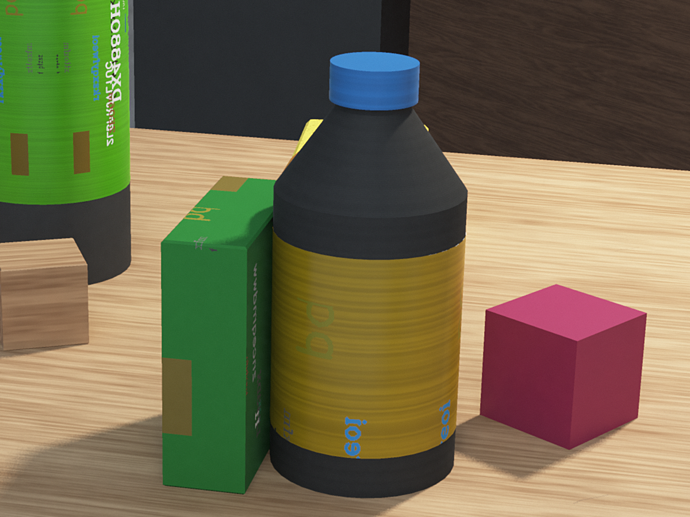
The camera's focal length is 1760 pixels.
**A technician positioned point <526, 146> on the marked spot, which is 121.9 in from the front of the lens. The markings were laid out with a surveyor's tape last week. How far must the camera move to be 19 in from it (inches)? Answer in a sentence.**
That would be 102.9 in.

